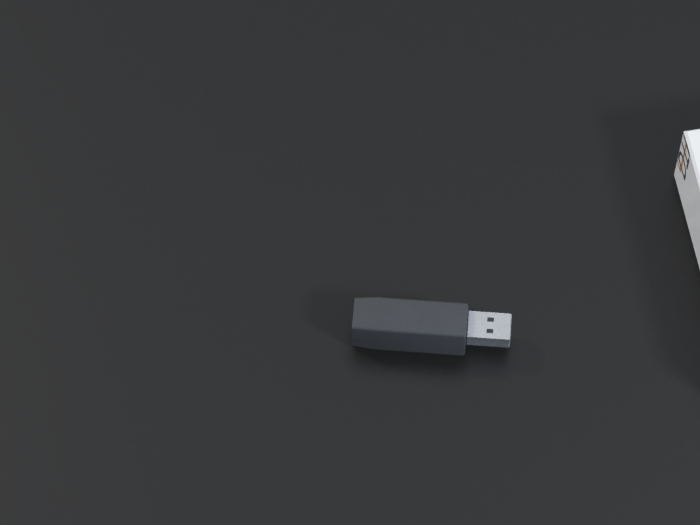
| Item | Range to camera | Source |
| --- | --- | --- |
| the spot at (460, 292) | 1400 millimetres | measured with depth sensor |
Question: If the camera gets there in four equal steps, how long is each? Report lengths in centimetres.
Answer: 35 cm

